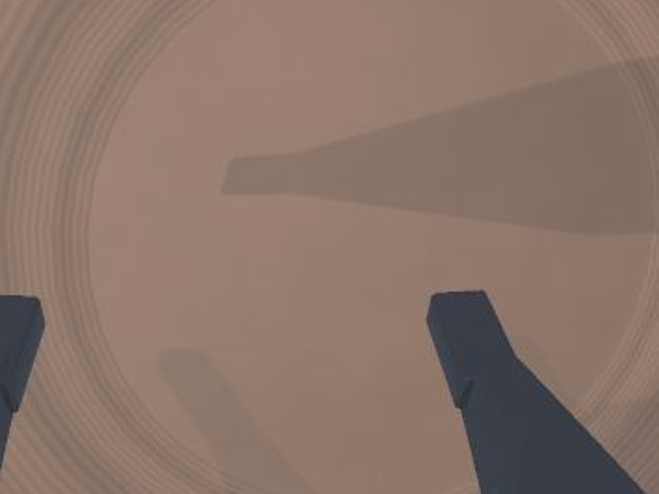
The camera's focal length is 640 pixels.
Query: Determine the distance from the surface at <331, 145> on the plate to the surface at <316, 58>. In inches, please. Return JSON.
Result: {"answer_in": 0.8}
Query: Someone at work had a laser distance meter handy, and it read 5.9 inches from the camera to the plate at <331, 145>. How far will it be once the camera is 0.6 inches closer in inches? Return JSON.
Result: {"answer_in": 5.3}
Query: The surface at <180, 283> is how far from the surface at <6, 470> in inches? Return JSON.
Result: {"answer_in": 2.9}
